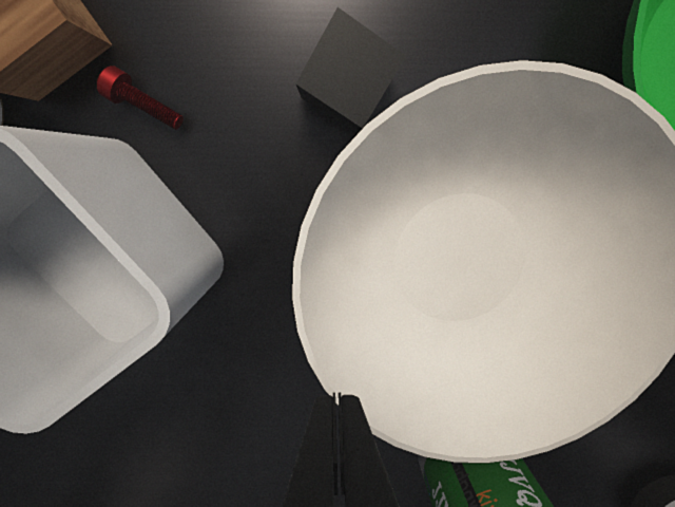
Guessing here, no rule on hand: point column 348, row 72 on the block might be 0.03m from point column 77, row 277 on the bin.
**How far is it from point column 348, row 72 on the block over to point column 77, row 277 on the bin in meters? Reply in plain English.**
Going straight from point column 348, row 72 on the block to point column 77, row 277 on the bin covers 0.18m.

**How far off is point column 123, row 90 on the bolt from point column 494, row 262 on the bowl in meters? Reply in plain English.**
Measured in 3D, the distance from point column 494, row 262 on the bowl to point column 123, row 90 on the bolt is 0.21m.

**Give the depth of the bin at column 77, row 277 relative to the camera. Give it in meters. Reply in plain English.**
Seen from the camera, the bin at column 77, row 277 lies at a depth of 0.2m.

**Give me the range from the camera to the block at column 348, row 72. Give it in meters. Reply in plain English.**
The camera sees the block at column 348, row 72 at a depth of 0.15m.

